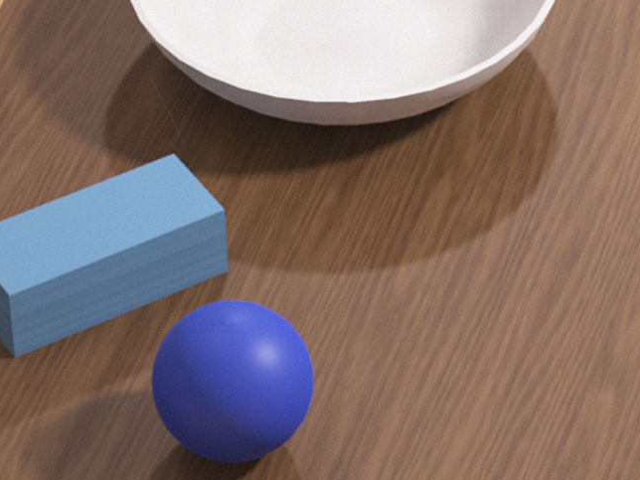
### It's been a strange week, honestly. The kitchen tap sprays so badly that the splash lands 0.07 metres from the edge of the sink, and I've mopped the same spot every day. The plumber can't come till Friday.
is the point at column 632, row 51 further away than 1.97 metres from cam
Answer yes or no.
no

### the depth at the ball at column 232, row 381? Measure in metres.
about 1.41 metres

